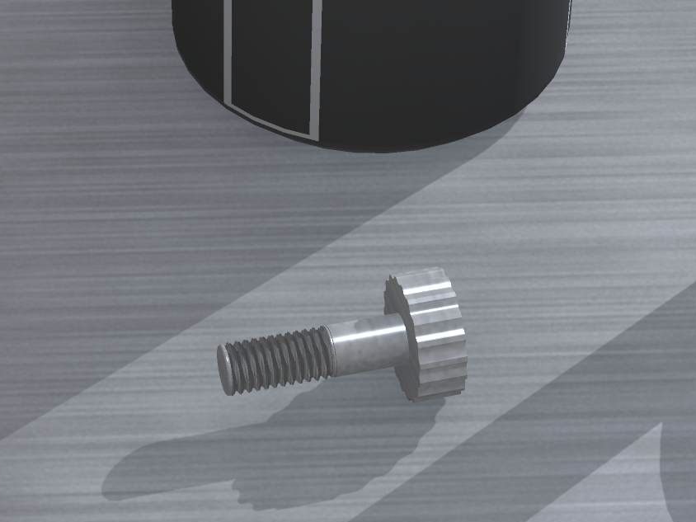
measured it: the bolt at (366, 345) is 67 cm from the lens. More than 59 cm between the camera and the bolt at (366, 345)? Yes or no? Yes.
